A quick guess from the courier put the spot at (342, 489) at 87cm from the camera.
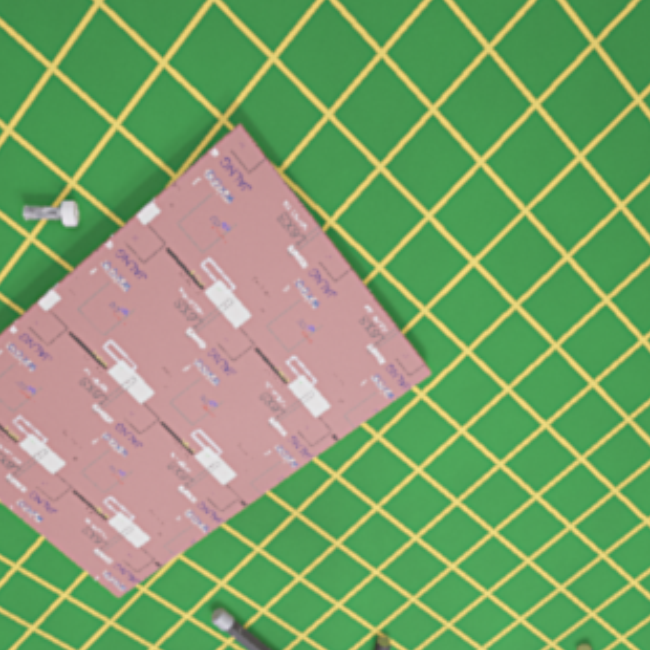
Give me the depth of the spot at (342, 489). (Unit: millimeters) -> Looks like 437 millimetres.
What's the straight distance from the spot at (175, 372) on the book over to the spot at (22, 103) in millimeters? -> Around 145 millimetres, point to point.
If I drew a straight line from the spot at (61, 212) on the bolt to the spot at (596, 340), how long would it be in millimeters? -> I get 293 millimetres.
